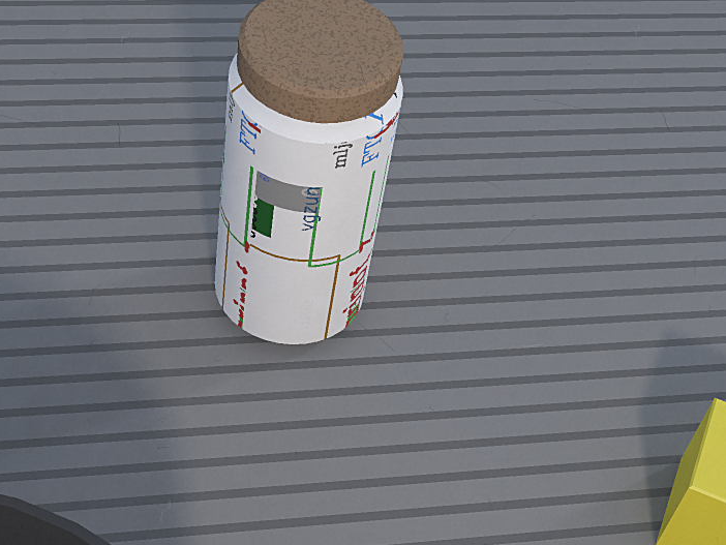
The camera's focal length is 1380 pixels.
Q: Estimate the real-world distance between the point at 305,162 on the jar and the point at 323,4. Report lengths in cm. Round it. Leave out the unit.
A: 6
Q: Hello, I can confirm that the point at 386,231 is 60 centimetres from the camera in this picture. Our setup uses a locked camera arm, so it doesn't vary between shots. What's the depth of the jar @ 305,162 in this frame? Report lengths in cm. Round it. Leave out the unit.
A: 47
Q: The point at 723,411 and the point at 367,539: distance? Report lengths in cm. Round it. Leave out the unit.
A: 14
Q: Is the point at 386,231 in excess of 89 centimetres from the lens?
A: No
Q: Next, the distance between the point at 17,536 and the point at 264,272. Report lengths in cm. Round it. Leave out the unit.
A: 17
